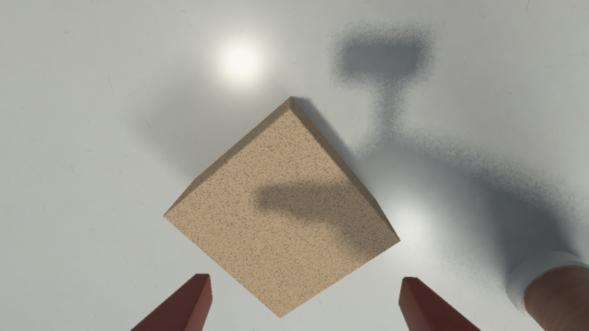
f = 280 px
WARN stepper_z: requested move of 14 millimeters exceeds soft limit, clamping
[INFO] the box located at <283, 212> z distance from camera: 217 millimeters
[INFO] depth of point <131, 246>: 318 millimeters
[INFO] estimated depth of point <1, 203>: 299 millimeters
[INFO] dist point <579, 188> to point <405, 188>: 184 millimeters
